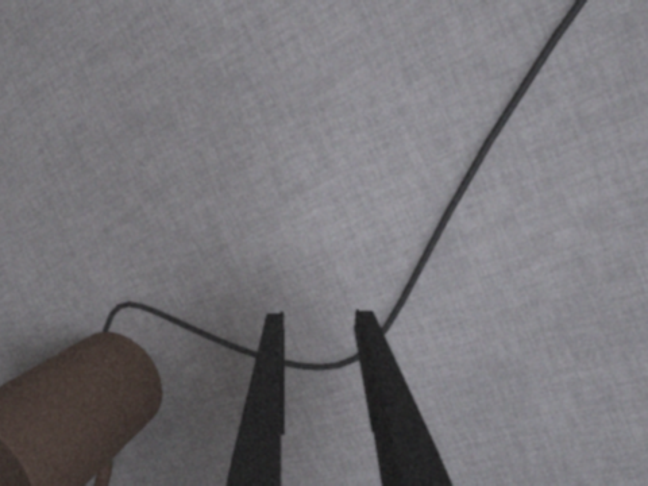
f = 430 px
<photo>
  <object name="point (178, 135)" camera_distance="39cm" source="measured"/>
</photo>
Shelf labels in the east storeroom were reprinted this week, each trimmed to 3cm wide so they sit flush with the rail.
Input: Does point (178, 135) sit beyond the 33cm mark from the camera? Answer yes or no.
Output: yes
